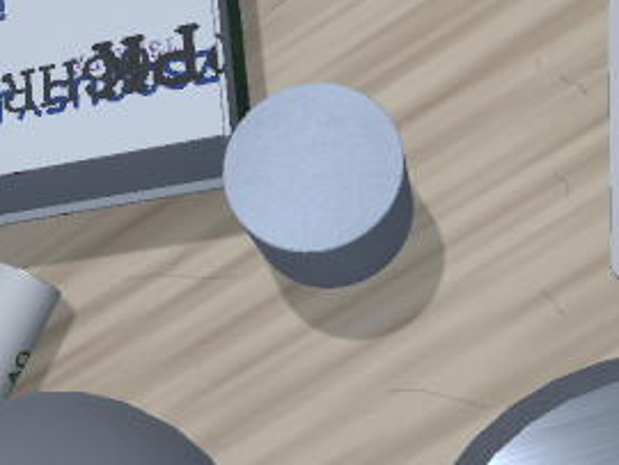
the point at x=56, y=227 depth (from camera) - 22.2 cm.
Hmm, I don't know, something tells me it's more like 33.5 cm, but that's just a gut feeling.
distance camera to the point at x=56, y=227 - 22.2 cm.
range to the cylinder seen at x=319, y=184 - 18.9 cm.
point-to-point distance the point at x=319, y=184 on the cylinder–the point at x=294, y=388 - 4.1 cm.
